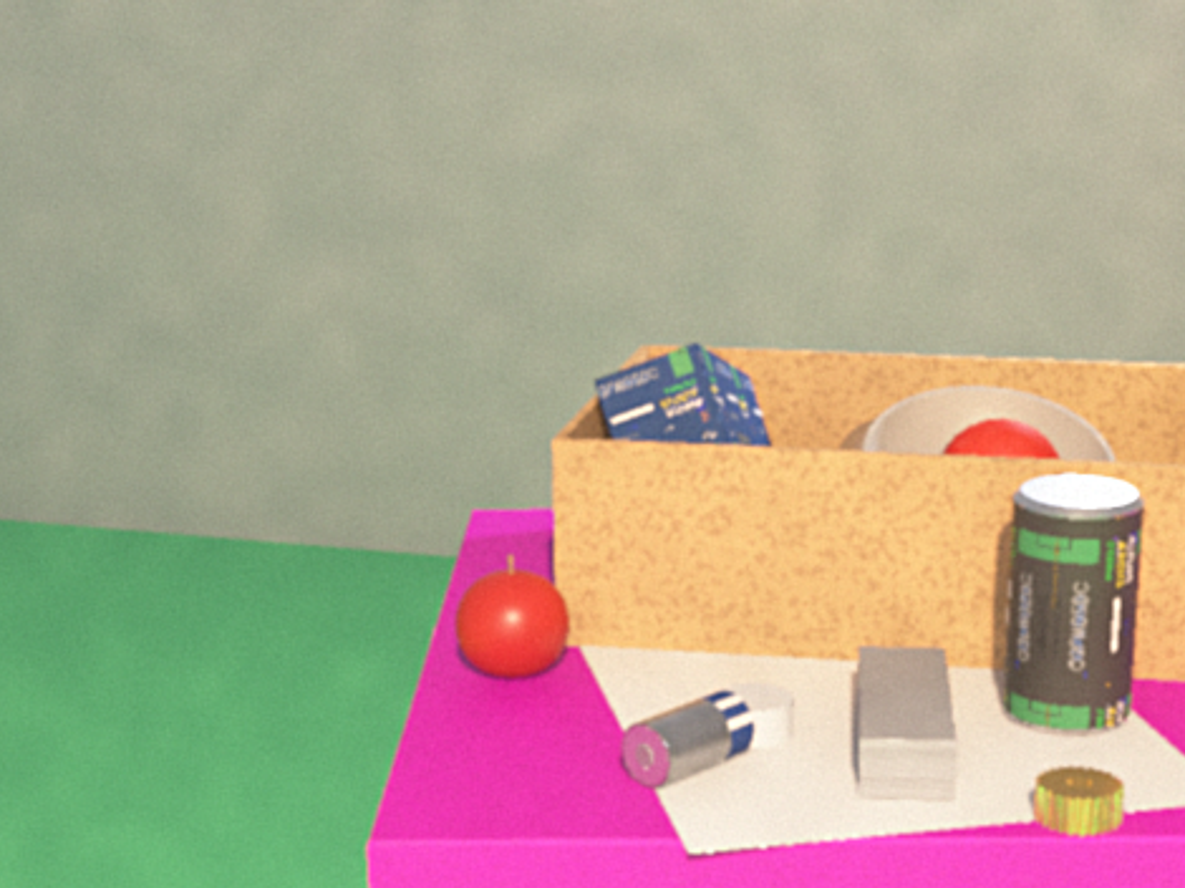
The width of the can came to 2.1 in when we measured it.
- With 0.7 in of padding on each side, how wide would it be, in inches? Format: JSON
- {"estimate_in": 3.5}
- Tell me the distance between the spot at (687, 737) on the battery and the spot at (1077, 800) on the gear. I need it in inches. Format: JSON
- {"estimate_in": 6.3}
